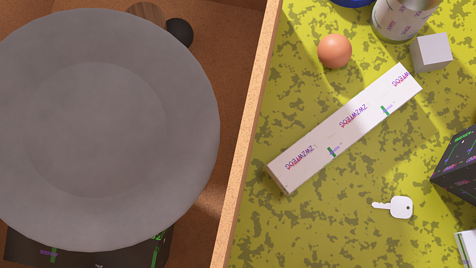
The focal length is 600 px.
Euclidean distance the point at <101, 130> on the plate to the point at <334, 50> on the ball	31 centimeters
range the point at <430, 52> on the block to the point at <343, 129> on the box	14 centimeters
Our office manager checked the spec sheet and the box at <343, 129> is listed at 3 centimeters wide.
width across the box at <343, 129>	3 centimeters
